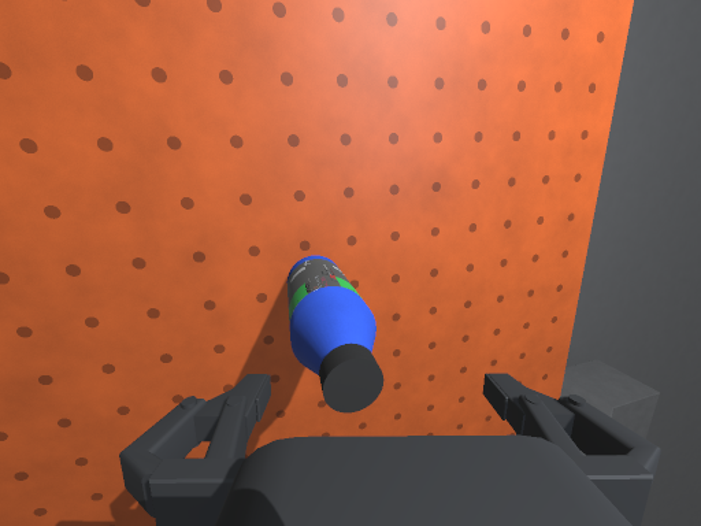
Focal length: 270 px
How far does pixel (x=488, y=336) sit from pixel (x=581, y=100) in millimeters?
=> about 294 millimetres
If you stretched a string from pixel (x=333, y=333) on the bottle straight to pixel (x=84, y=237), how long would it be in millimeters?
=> about 228 millimetres
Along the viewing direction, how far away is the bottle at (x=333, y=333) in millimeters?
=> about 143 millimetres
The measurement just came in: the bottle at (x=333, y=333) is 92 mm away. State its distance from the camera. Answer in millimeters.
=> 92 millimetres
